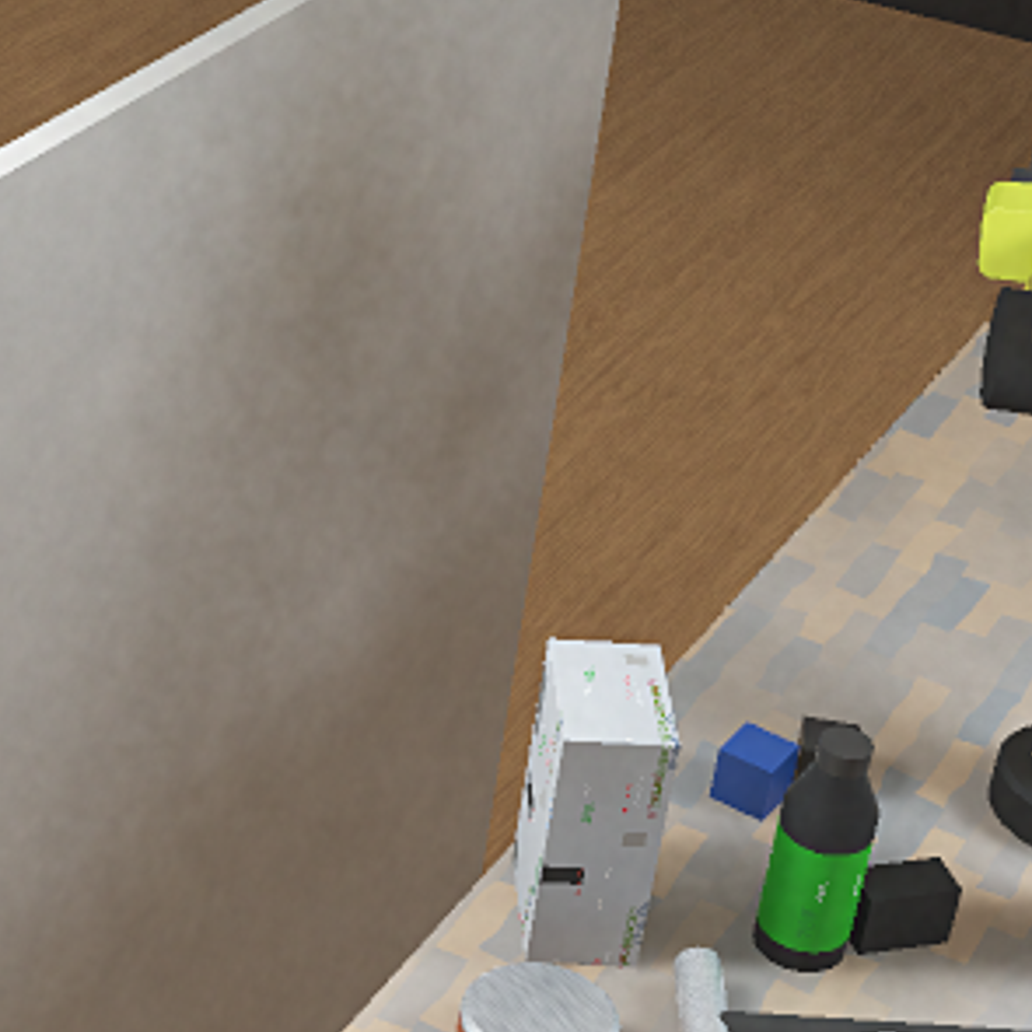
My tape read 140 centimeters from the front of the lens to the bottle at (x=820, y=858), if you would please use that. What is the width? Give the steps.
Depth ≈ 140.0 cm (as stated)
Edges: (774, 837), (865, 860)
Size in the image = √((865 − 774)² + (860 − 837)²) = 94 px
Focal length ≈ 3040 px
Physical size = depth × size in the image / focal length = 140.0 × 94 / 3040 = 4.3 cm
